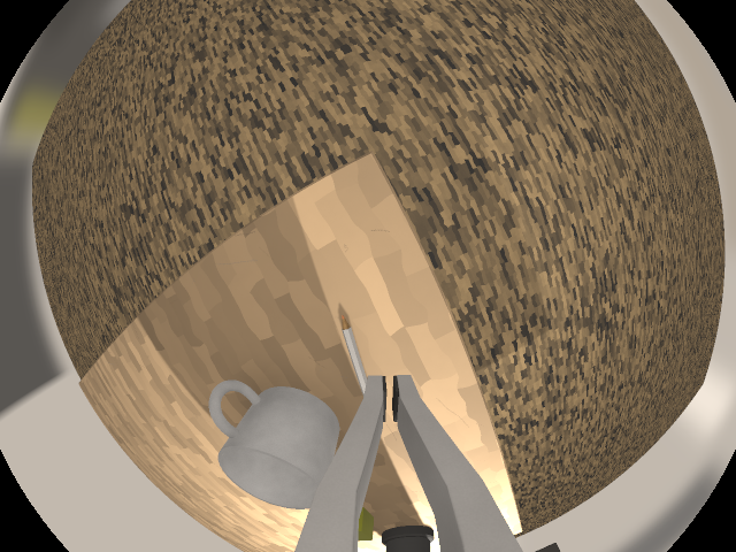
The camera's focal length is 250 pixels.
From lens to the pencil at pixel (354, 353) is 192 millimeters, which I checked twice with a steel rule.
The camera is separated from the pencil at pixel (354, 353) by 192 millimeters.
